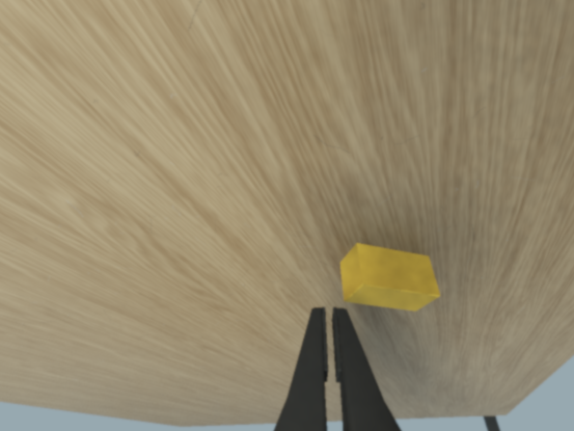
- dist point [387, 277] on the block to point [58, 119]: 6 inches
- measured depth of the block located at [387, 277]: 7 inches
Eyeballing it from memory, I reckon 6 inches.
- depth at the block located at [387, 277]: 7 inches
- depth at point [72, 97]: 4 inches
